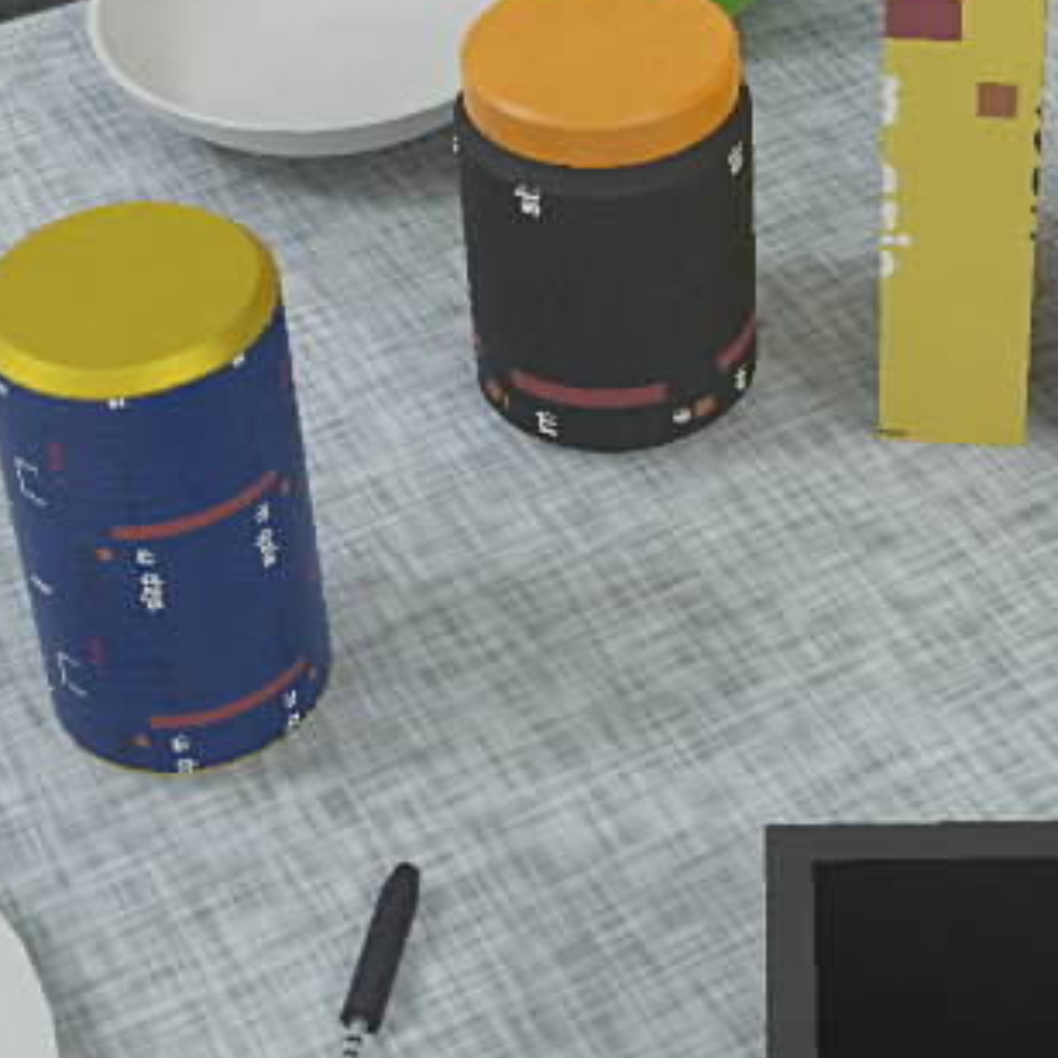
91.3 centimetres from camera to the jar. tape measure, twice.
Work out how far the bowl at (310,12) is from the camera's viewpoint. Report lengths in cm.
118.2 centimetres
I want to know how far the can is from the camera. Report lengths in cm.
79.9 centimetres
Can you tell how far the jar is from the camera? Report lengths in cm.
91.3 centimetres
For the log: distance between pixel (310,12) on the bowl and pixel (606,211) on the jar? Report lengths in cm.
31 centimetres
